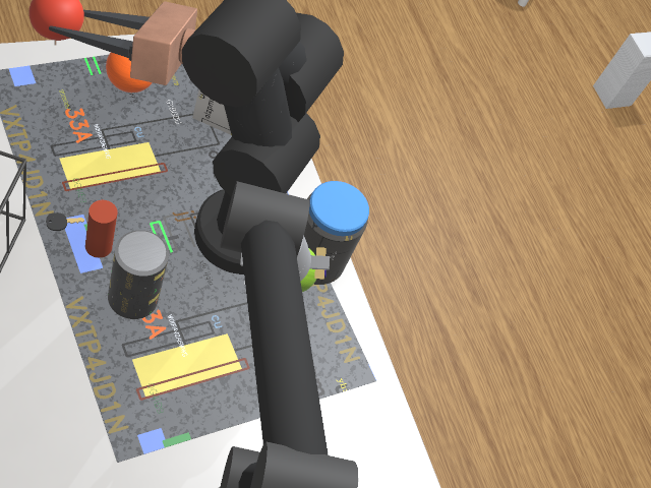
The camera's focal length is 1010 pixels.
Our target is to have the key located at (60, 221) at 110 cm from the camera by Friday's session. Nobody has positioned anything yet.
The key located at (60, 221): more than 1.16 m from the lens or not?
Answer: Yes
